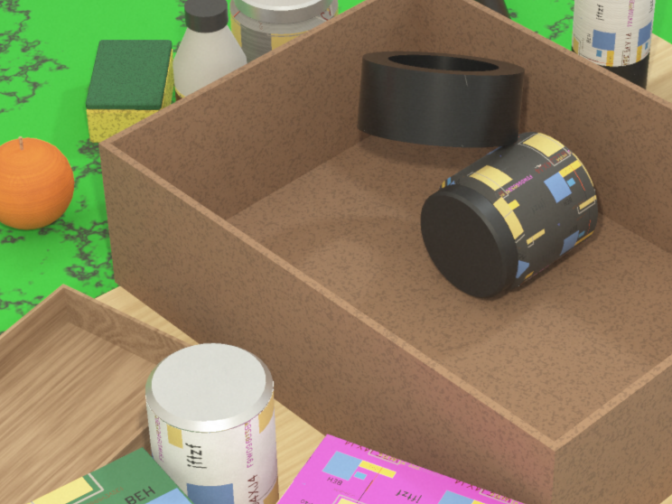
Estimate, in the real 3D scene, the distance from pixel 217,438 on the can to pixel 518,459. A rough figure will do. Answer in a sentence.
The distance from pixel 217,438 on the can to pixel 518,459 is 17 cm.
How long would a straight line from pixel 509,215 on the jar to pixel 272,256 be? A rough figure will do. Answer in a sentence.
A straight line from pixel 509,215 on the jar to pixel 272,256 would be 18 cm long.
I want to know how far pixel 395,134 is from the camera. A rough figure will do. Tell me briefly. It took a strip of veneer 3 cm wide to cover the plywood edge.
The range from the camera to pixel 395,134 is 132 cm.
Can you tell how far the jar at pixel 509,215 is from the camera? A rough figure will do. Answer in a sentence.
Relative to the camera, the jar at pixel 509,215 sits at a depth of 131 cm.
